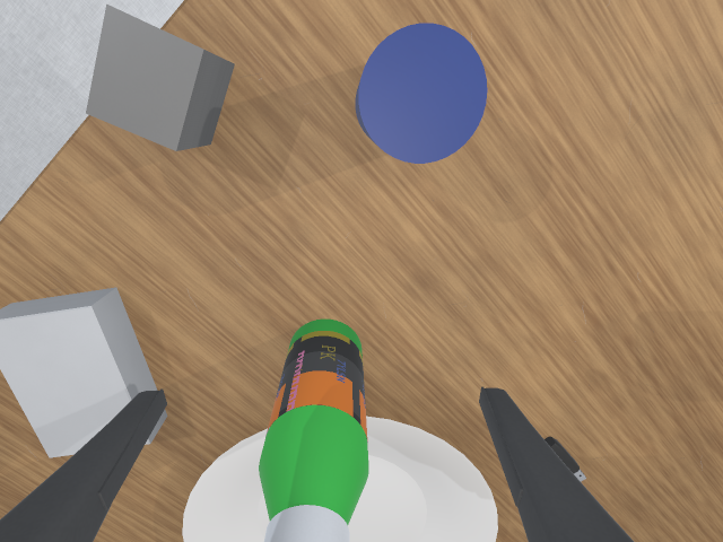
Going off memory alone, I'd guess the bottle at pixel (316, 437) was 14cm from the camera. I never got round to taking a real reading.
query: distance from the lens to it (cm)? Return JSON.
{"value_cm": 16.1}
